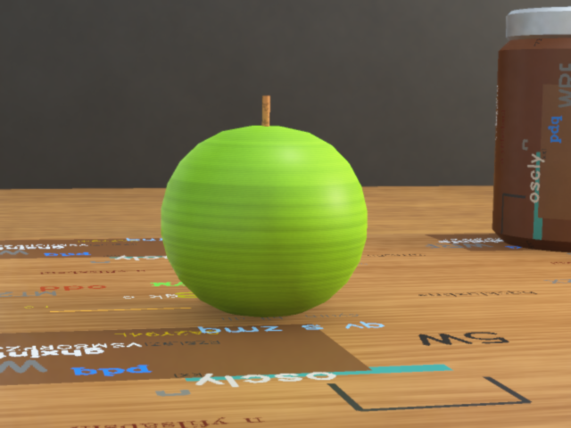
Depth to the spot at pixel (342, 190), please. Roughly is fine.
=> It's roughly 15 inches from the lens.
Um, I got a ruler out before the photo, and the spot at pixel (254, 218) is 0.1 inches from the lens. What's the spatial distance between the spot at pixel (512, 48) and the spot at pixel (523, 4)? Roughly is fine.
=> 18 inches
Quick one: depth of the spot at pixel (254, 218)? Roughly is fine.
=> About 14 inches, going by the photo. Is 0.1 inches a typo?
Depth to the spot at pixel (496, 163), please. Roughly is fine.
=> It's about 24 inches away.
